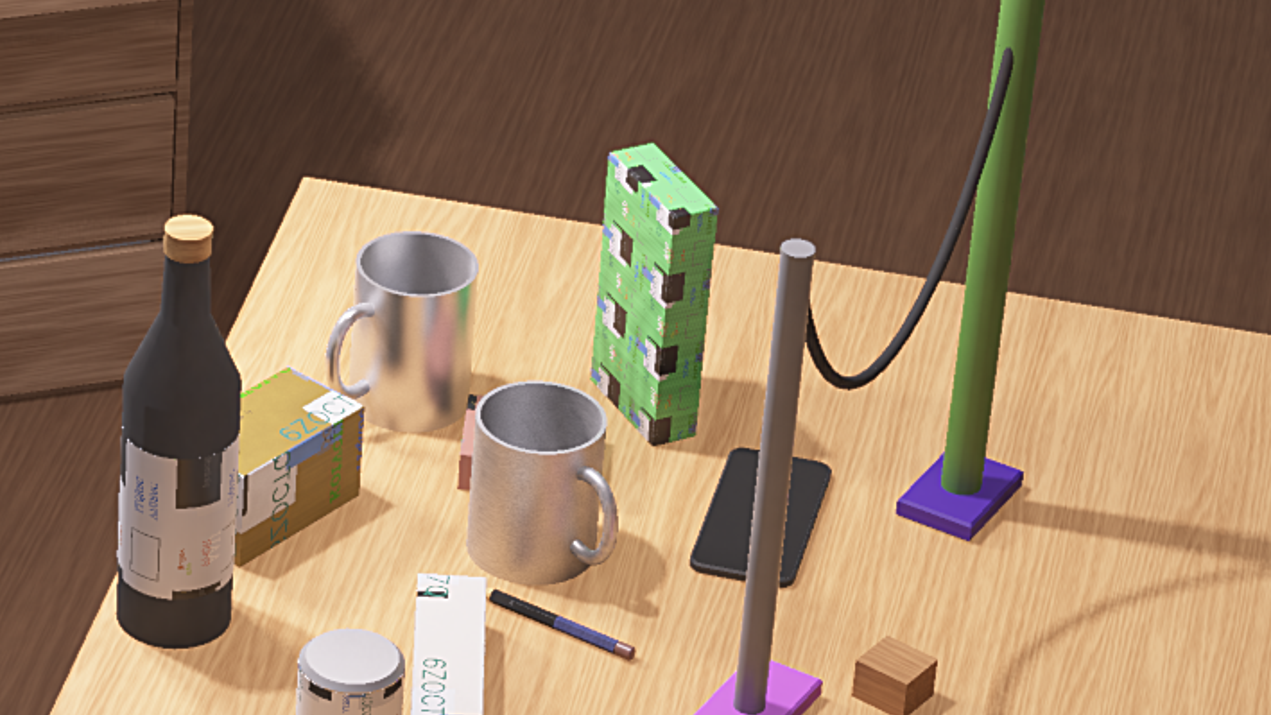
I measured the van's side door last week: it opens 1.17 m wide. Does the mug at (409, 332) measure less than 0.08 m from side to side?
Nope
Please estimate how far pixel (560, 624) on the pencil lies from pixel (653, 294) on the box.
About 0.27 m apart.
